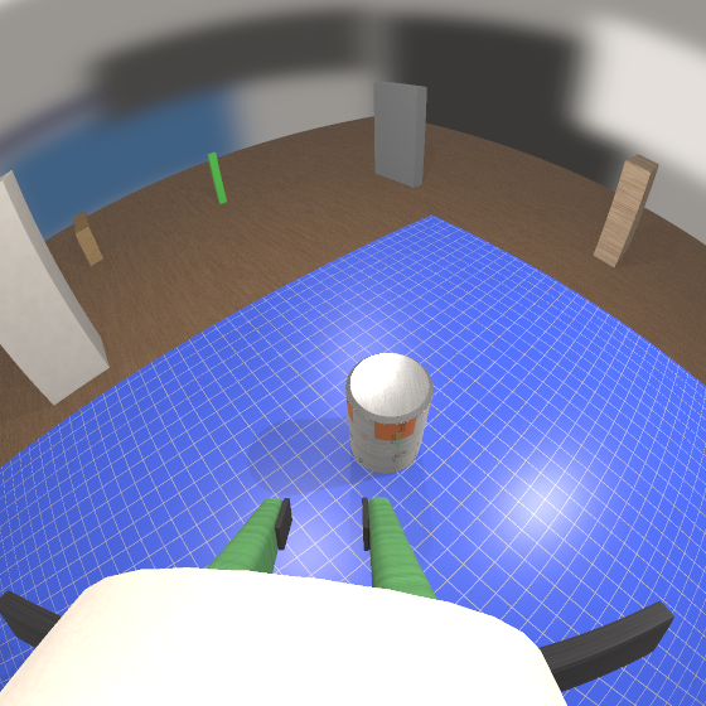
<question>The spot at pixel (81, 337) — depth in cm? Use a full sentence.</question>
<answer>The distance between the lens and the spot at pixel (81, 337) is 146.6 centimetres.</answer>
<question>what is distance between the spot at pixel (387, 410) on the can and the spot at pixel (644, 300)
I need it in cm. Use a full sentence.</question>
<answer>The distance from the spot at pixel (387, 410) on the can to the spot at pixel (644, 300) is 257.6 centimetres.</answer>
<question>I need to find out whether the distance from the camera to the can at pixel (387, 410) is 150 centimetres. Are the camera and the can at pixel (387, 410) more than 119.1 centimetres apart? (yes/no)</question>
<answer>No.</answer>
